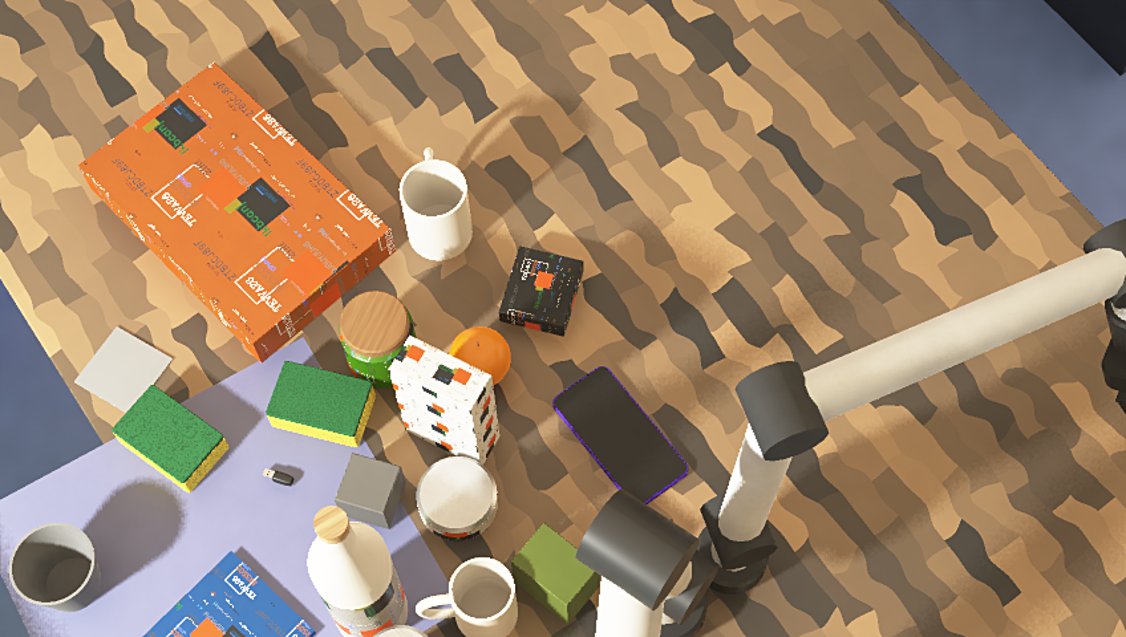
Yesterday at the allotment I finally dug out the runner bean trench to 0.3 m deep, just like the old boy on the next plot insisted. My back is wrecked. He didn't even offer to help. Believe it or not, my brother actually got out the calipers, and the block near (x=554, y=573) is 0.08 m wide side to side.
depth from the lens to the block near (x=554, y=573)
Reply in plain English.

Depth: 1.56 m.

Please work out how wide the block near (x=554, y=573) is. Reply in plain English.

0.08 m, as you mentioned.

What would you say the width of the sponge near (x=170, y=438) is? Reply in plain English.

0.07 m wide.

